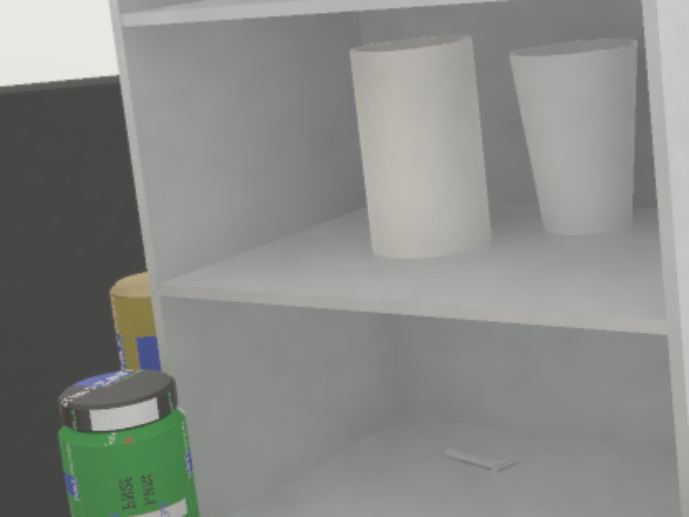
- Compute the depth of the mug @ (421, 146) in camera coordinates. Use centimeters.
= 80.4
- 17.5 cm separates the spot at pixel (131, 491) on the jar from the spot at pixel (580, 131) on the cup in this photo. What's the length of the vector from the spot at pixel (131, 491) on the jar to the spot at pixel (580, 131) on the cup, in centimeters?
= 17.5
